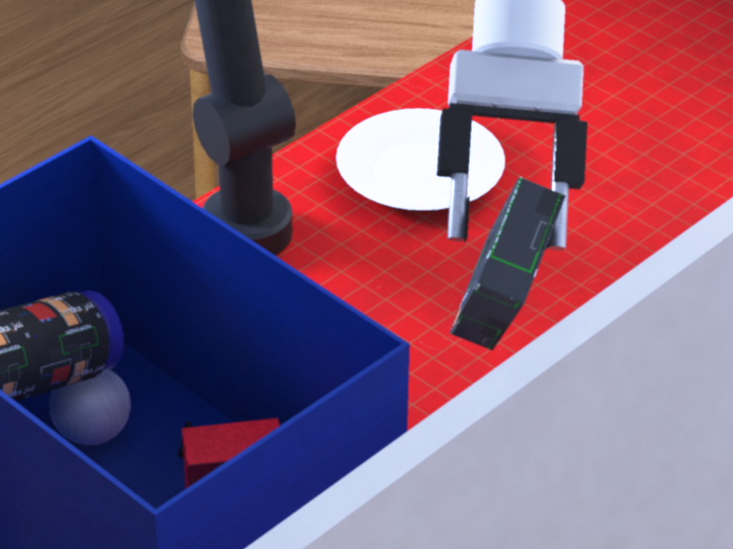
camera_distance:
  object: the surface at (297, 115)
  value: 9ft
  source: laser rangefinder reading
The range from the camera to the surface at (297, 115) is 9ft.
